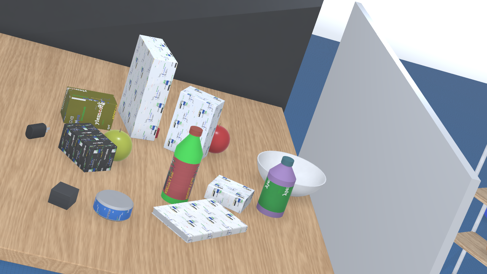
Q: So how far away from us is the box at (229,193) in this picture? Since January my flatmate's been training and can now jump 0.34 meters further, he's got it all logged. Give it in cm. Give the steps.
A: Physical size ≈ 11.0 cm
Edges: (208, 184), (249, 203)
Size in the image = √((249 − 208)² + (203 − 184)²) = 45 px
Focal length ≈ 1010 px
Depth = focal length × physical size ÷ size in the image = 1010 × 11.0 ÷ 45 = 246.9 cm
